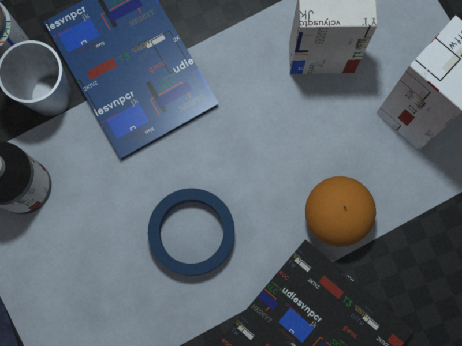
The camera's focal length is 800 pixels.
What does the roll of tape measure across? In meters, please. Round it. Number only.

0.1

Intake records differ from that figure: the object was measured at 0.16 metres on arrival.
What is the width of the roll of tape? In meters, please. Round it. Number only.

0.16

